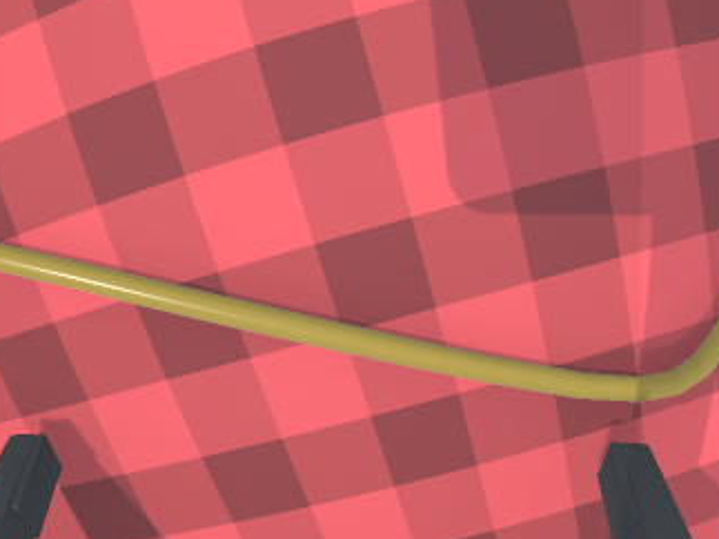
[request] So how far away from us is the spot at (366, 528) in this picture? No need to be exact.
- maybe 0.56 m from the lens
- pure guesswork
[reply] About 0.14 m
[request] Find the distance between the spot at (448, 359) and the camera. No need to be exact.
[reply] About 0.12 m
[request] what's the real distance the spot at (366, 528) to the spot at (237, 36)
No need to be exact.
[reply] About 0.1 m
